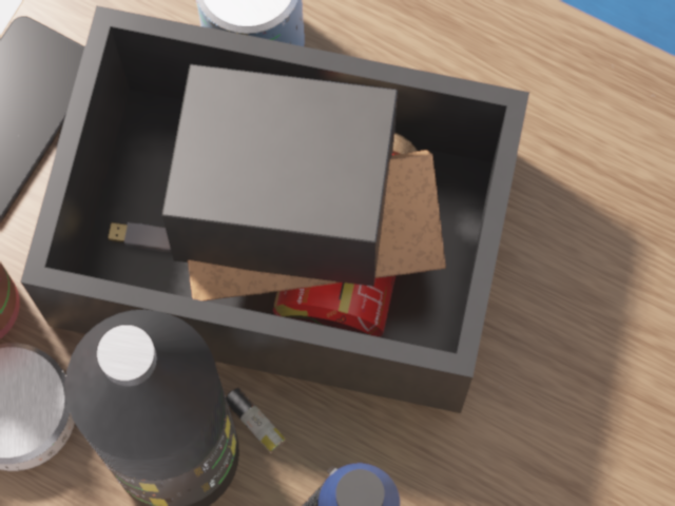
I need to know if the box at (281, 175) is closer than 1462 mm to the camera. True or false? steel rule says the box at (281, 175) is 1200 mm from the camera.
True.
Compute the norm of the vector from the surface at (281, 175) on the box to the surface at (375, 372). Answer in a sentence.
The surface at (281, 175) on the box and the surface at (375, 372) are 162 mm apart.
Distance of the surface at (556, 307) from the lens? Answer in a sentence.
The distance between the lens and the surface at (556, 307) is 1354 mm.
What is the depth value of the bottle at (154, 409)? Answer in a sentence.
Along the camera's viewing axis, the bottle at (154, 409) is 1049 mm out.
